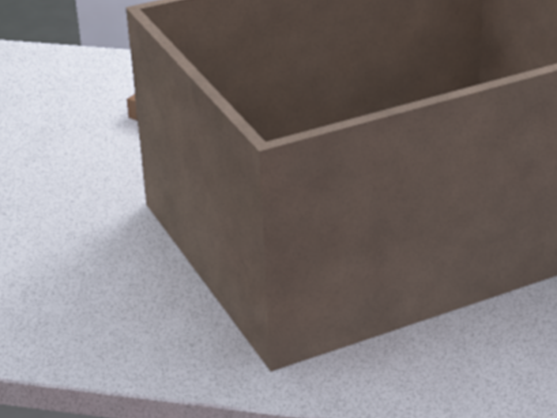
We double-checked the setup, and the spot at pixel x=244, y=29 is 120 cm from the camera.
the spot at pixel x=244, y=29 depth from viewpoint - 120 cm
